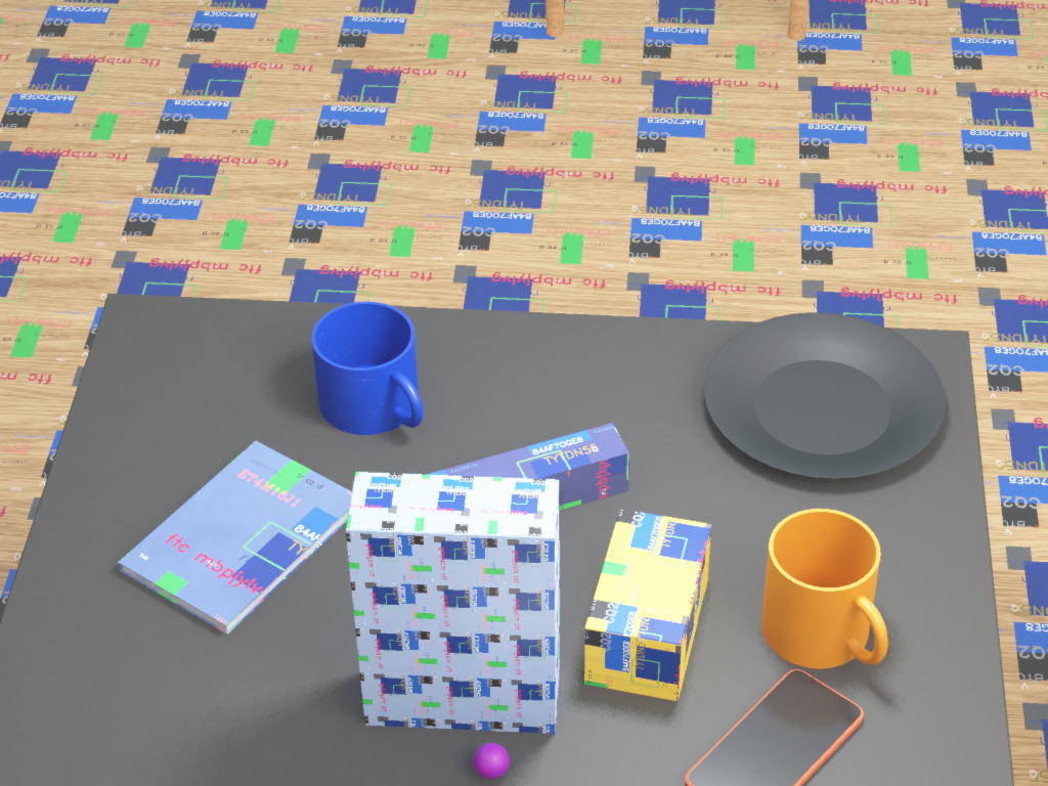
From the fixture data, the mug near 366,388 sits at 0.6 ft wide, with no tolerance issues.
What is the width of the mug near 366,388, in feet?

0.6 ft.

